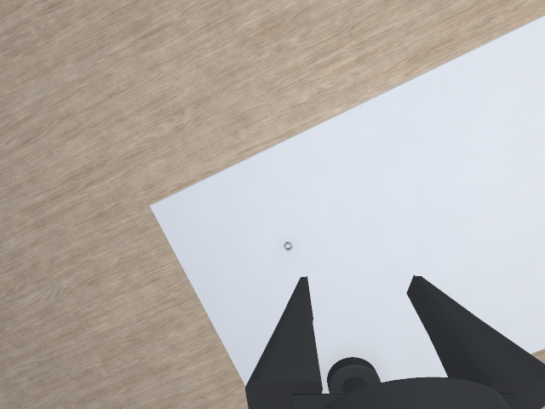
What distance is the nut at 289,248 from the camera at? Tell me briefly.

It's 0.421 m away.

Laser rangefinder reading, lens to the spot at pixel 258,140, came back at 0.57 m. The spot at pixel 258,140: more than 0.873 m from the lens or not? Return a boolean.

False

